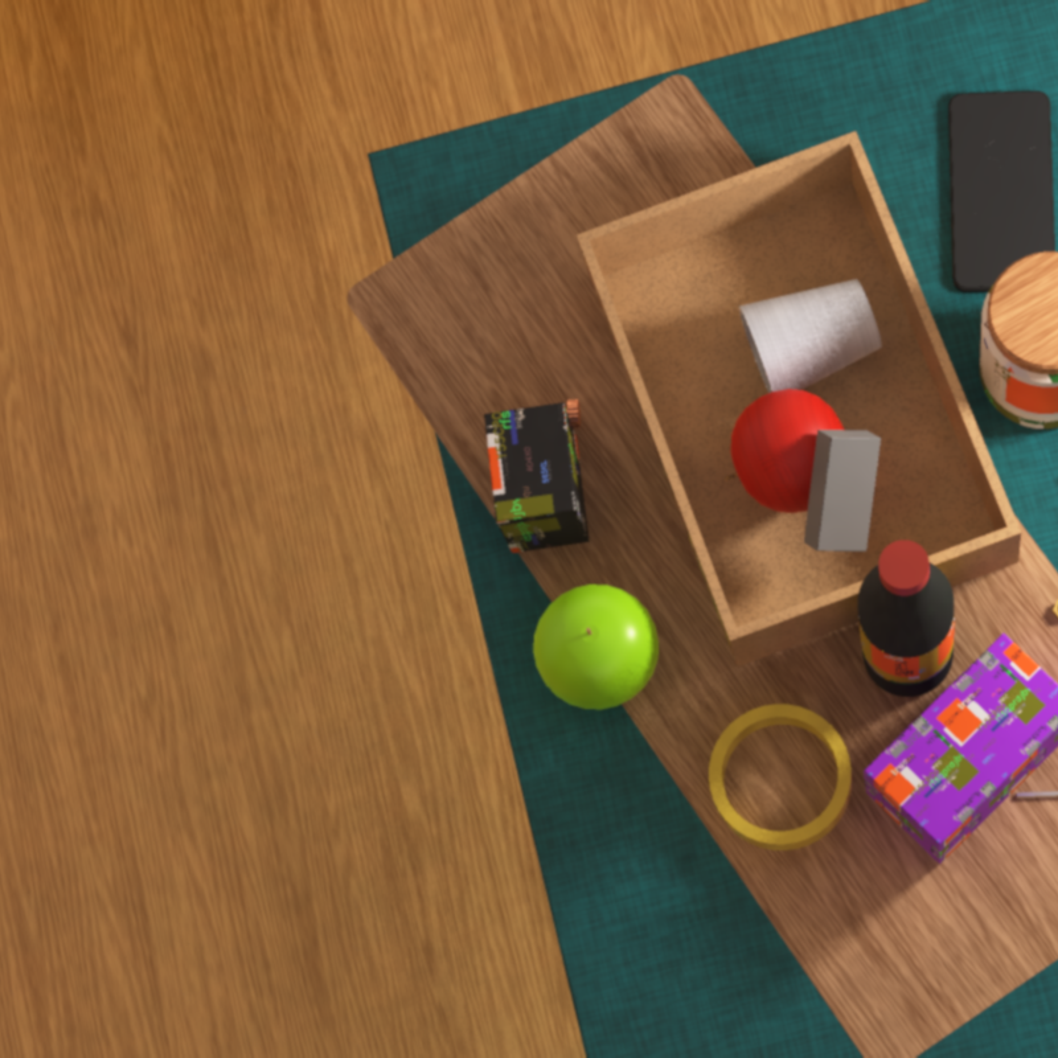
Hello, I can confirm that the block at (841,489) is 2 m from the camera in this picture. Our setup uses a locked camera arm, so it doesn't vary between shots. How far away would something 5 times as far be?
10 m
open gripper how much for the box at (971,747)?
0.08 m
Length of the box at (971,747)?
0.13 m
